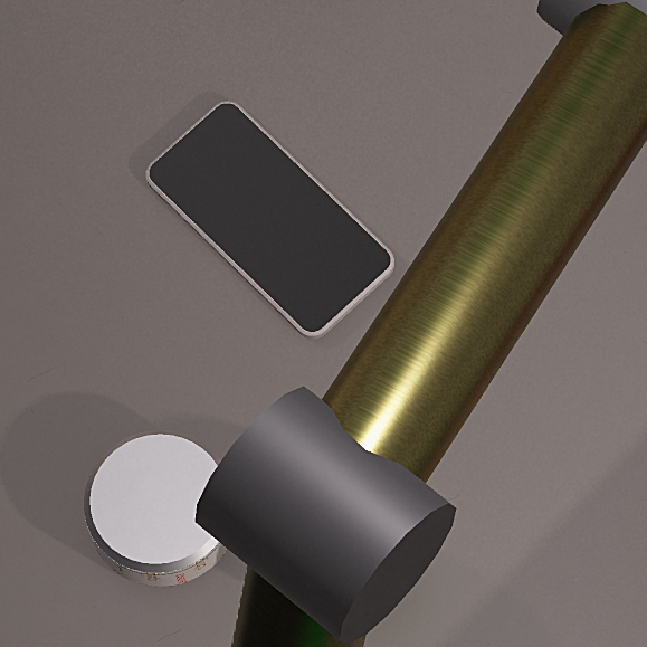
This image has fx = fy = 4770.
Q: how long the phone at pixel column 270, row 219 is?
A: 0.15 m
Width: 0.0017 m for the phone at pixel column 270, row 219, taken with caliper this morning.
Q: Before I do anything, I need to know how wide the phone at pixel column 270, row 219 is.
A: 0.0017 m can't be right. It looks like about 0.07 m.
